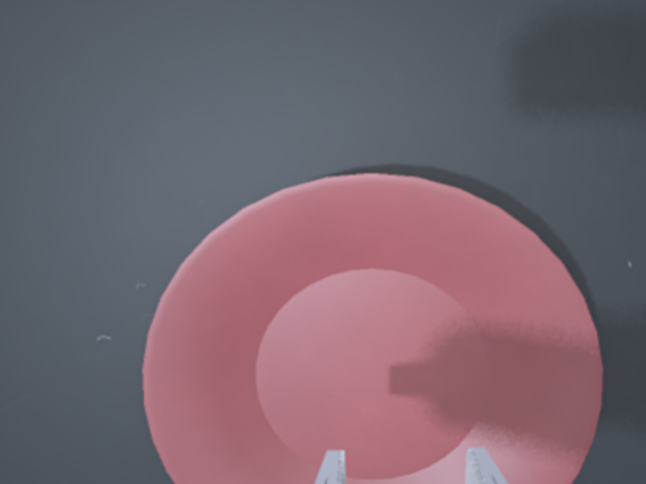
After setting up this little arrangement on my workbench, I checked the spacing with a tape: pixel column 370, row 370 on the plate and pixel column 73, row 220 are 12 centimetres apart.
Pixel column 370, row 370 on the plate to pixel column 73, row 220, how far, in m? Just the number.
0.12

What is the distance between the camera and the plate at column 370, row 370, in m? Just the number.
0.16

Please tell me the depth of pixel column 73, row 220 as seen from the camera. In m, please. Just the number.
0.165

